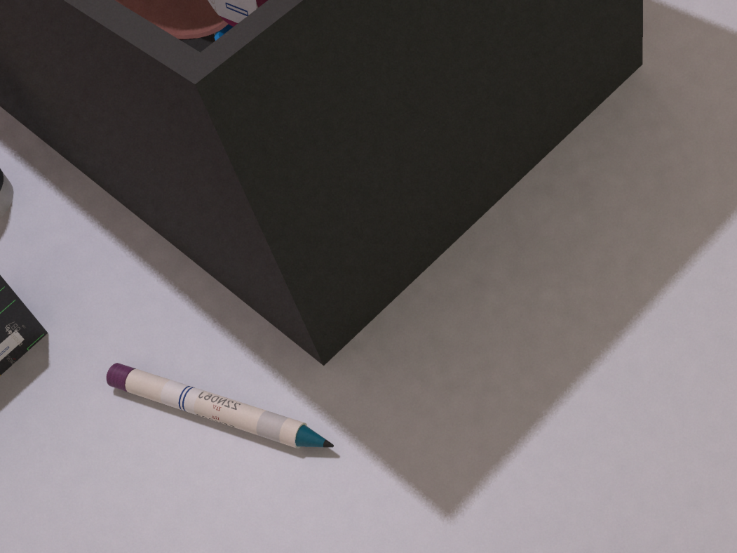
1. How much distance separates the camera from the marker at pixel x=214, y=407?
Looks like 0.567m.
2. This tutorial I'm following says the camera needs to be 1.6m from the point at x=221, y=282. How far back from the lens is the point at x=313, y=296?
About 0.545m from the camera.
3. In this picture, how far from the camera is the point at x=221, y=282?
0.636m.
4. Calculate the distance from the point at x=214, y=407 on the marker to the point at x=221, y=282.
It comes to 0.098m.
